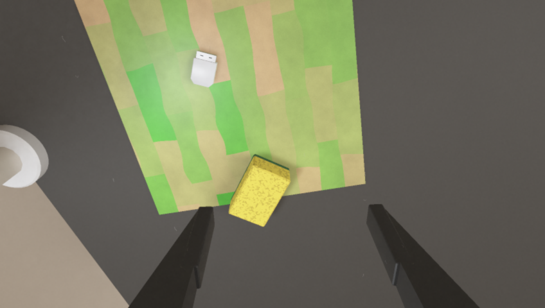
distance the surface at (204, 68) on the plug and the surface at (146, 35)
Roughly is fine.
8cm.
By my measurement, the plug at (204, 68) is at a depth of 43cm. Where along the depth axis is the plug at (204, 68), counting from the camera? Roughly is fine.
43cm.
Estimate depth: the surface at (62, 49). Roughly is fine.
43cm.
